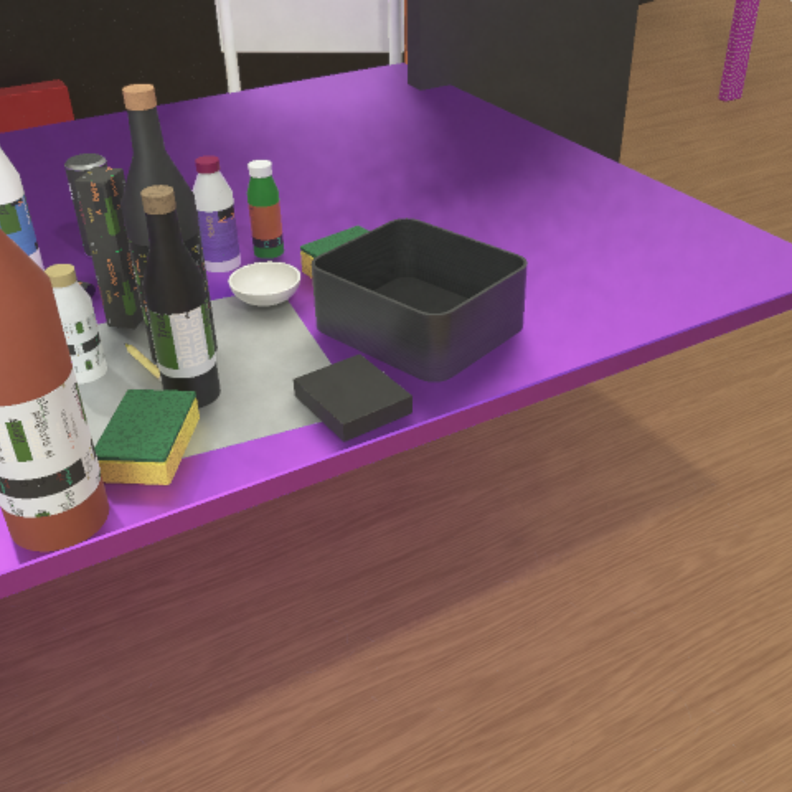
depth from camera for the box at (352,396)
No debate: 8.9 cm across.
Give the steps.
Physical size = 8.9 cm (from the question)
Edge pixels: (313, 412), (390, 379)
Size in the image = √((390 - 313)² + (412 - 379)²) = 84 px
Focal length ≈ 930 px
Distance = focal length × physical size / size in the image = 930 × 8.9 / 84 = 98.5 cm
